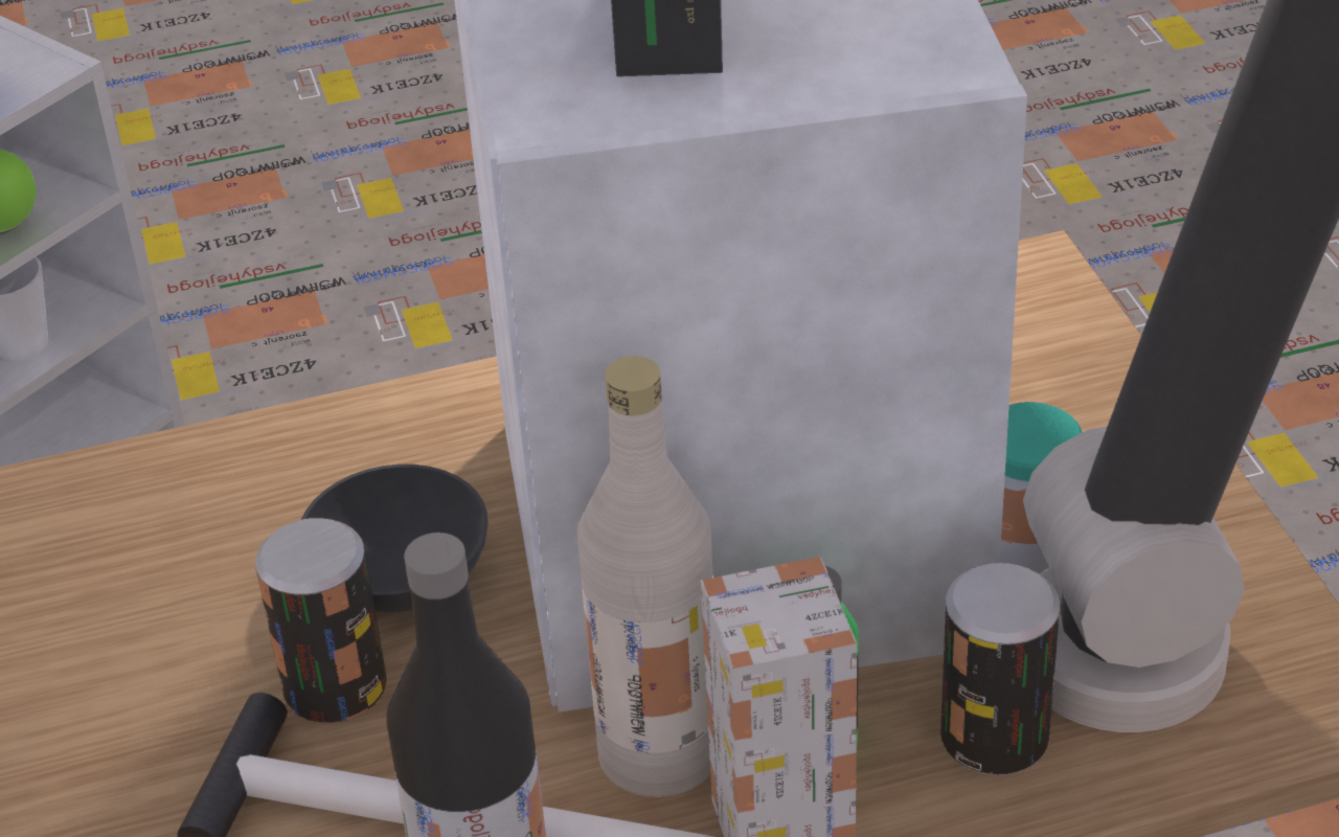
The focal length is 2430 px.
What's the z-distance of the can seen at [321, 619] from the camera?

1.5m

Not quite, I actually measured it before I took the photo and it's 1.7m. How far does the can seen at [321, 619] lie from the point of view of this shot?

1.7m

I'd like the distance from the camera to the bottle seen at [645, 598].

1.6m

